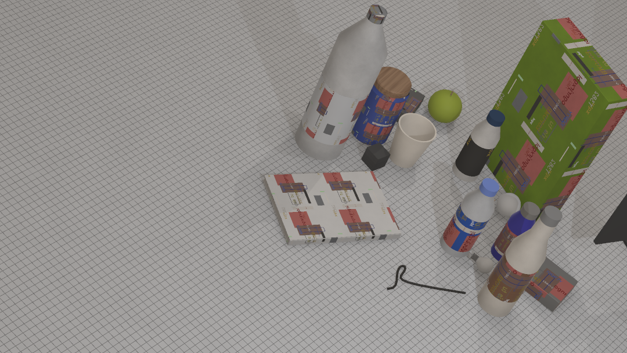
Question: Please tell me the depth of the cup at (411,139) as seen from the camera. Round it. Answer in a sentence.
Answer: The camera depth at the cup at (411,139) is 2.3m.

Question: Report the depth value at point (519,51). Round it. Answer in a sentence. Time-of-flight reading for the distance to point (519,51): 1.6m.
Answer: In camera coordinates, point (519,51) has a depth of 1.6m.

